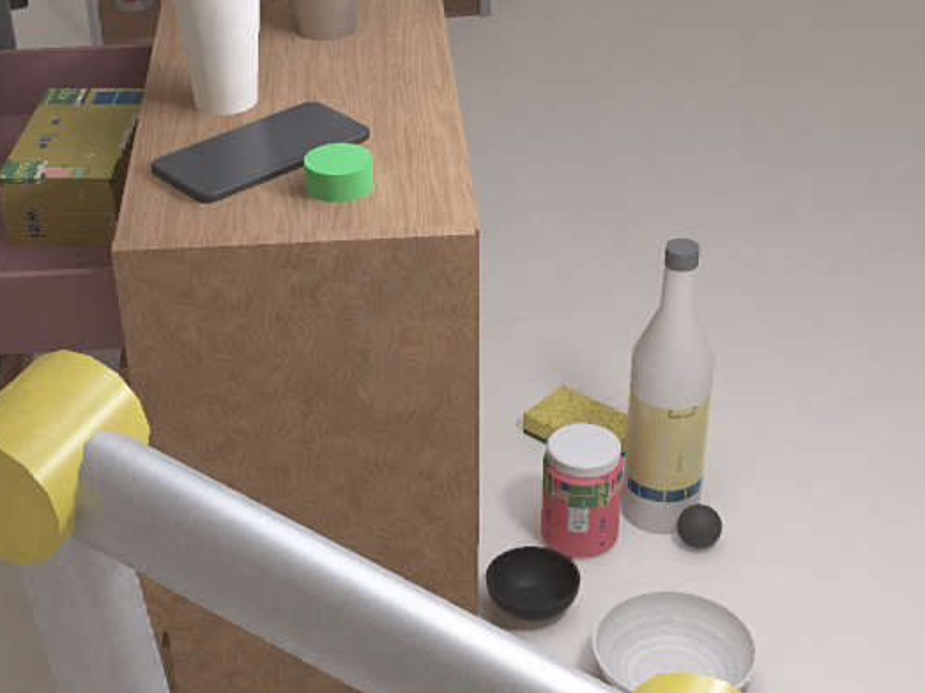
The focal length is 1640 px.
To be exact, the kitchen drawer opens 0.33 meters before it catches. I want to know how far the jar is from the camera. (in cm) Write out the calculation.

True size ≈ 12.7 cm
Opposite edges: (578, 557), (584, 425)
Size in pixels = sqrt((584 - 578)^2 + (557 - 425)^2) = 132 px
Distance from the camera = focal length * true size / size in pixels = 1640 * 12.7 / 132 = 157.8 cm
